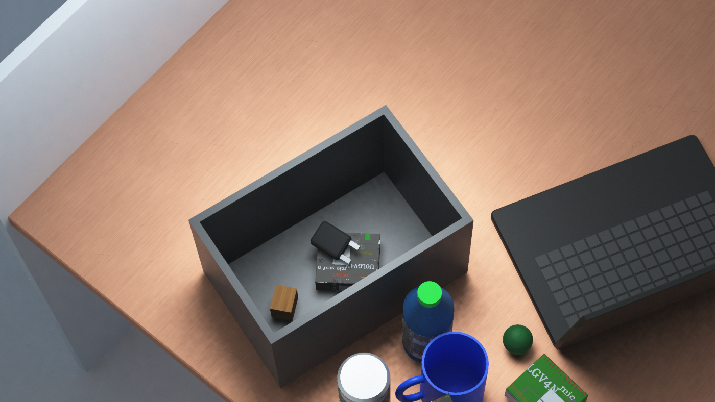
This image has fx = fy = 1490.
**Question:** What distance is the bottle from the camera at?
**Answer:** around 1.86 m

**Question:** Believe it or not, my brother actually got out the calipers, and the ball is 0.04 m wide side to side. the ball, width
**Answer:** 0.04 m

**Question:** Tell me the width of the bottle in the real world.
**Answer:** around 0.06 m

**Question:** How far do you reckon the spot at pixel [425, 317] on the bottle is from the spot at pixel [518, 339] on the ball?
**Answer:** around 0.16 m

